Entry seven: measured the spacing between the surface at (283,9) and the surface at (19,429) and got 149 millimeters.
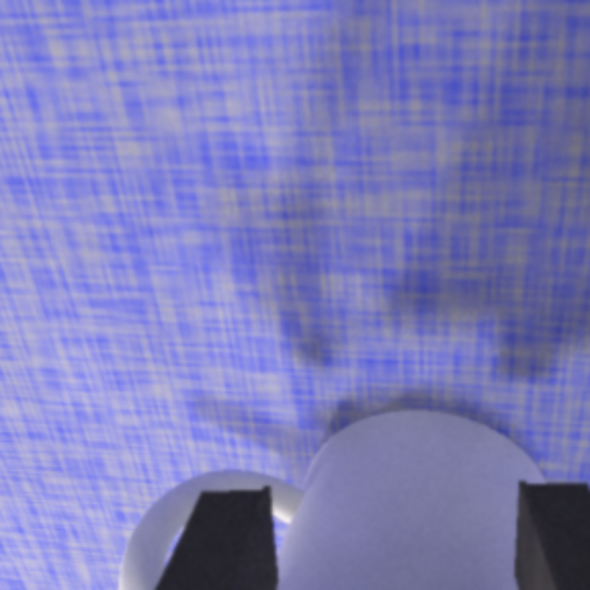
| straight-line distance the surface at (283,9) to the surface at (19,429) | 149 millimeters. |
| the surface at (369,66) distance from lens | 121 millimeters. |
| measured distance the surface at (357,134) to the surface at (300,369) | 65 millimeters. |
